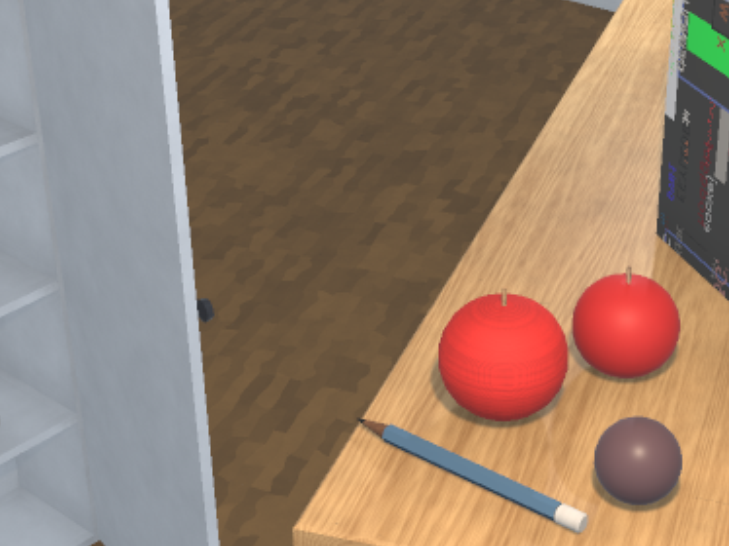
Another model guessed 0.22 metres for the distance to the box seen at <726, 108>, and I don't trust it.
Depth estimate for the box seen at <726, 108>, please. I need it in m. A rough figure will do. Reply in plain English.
The camera is 0.85 metres from the box seen at <726, 108>.

